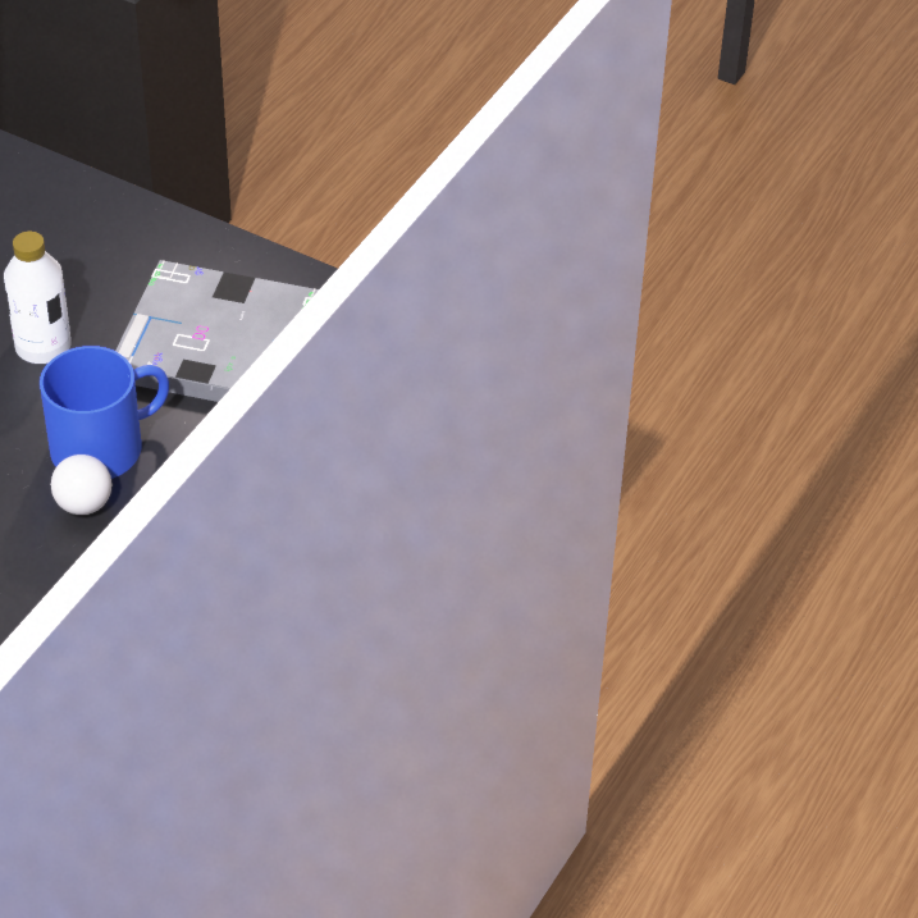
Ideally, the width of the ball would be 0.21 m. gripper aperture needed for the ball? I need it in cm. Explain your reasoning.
Depth ≈ 228.3 cm
Opposite edges: (51, 484), (110, 484)
Apparent size = 110 − 51 = 59 px
Focal length ≈ 2460 px
True size = depth × apparent size ÷ focal length = 228.3 × 59 ÷ 2460 = 5.5 cm
